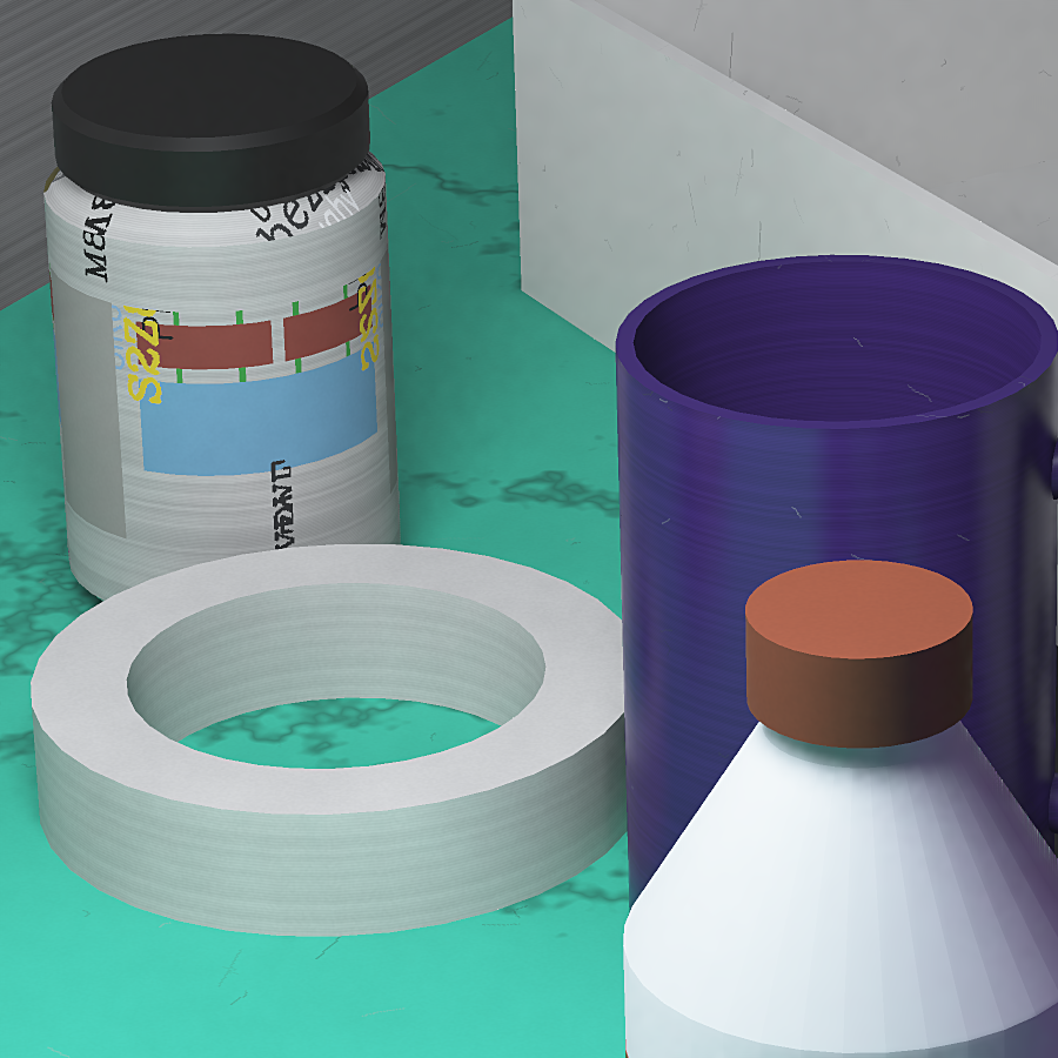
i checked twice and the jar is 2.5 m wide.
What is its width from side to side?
Roughly 2.5 inches. The 2.5 m figure must have the wrong number or unit.
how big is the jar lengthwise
4 inches
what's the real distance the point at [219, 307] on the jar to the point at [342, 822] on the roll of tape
5 inches
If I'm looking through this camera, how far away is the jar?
43.5 inches
